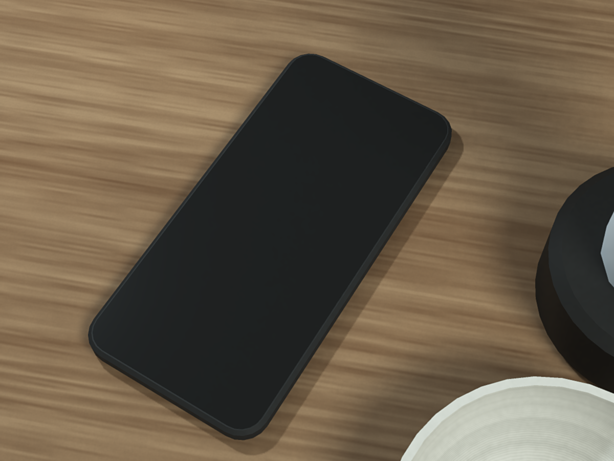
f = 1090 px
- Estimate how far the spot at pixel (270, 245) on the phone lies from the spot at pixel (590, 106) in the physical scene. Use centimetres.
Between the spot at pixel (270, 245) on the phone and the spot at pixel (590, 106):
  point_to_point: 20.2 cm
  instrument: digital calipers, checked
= 20.2
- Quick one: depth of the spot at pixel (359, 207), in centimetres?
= 57.4
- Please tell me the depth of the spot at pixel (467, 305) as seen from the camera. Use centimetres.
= 55.9
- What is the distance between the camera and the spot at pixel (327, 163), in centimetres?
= 58.7
